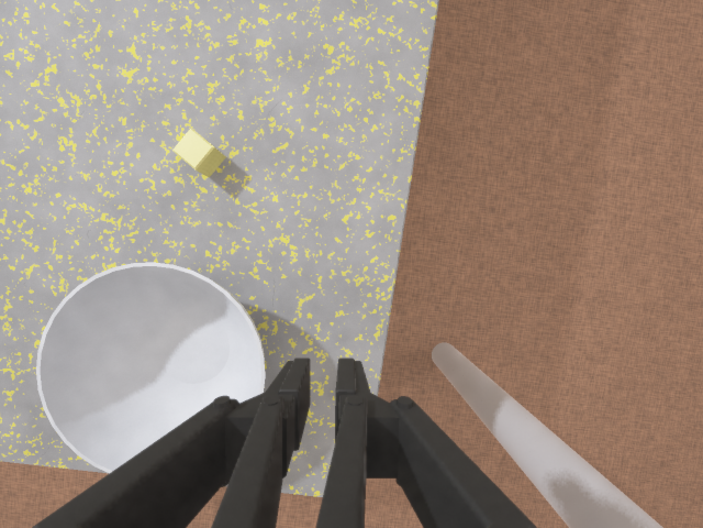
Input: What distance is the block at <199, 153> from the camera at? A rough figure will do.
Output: ~25 centimeters
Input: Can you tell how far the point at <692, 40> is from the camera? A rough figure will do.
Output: ~93 centimeters
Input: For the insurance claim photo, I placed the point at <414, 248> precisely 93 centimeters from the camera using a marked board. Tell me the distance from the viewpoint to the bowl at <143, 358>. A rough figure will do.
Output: ~27 centimeters
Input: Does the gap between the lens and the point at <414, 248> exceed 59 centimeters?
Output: Yep
